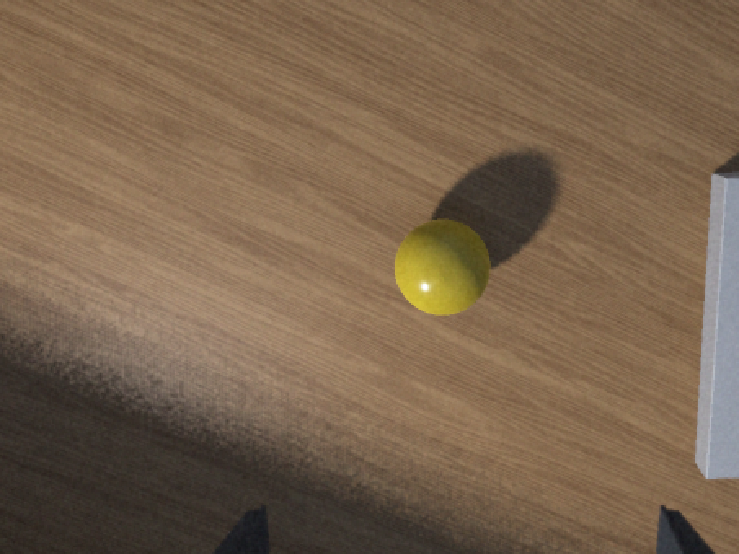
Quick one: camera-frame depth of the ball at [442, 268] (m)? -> 0.392 m.
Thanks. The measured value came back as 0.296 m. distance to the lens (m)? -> 0.296 m.
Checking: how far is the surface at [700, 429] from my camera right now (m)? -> 0.336 m.
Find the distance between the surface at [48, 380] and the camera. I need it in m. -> 0.379 m.
